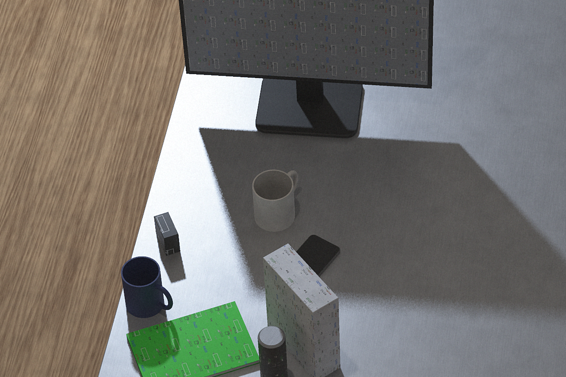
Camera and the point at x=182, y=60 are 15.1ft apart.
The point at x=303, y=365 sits 11.2ft from the camera.
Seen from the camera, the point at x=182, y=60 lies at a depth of 15.1ft.
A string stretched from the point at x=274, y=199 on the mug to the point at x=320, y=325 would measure 1ft.
